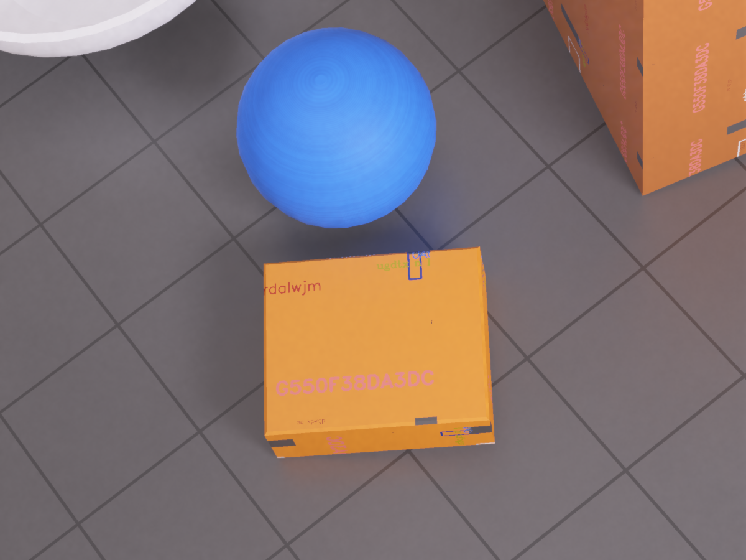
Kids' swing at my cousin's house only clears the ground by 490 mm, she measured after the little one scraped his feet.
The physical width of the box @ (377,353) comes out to 62 mm.
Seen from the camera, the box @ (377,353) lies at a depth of 505 mm.
